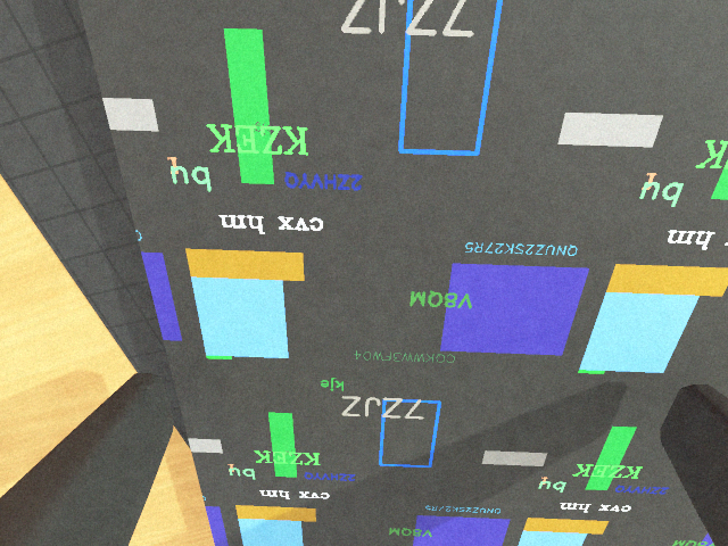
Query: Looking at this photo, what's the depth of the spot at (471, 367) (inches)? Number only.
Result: 4.1
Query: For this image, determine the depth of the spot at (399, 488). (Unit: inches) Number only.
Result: 5.1
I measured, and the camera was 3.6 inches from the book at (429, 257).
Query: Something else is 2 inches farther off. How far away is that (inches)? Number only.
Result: 5.6
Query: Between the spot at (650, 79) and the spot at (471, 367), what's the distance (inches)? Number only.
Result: 2.5
